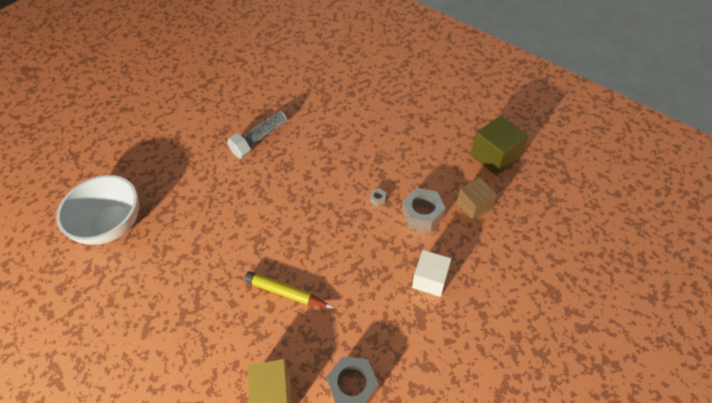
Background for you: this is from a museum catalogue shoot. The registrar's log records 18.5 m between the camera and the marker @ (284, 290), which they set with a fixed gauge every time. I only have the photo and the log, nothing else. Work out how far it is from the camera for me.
It looks closer to 18.5 inches, so I'd double-check that 18.5 m.

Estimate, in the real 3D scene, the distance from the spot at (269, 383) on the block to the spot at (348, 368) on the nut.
2.7 inches

